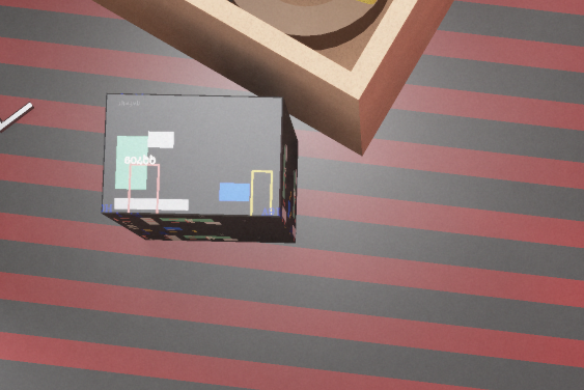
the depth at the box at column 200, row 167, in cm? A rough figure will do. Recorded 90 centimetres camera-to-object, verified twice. 90
